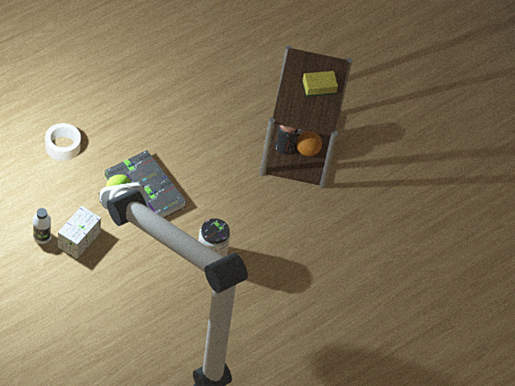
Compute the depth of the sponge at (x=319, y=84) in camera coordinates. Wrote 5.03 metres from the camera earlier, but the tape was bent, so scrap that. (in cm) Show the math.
Real size ≈ 6.5 cm
Edges: (319, 73), (321, 94)
Size in the image = √((321 − 319)² + (94 − 73)²) = 21 px
Focal length ≈ 1700 px
Distance from the camera = focal length × real size ÷ size in the image = 1700 × 6.5 ÷ 21 = 526.2 cm
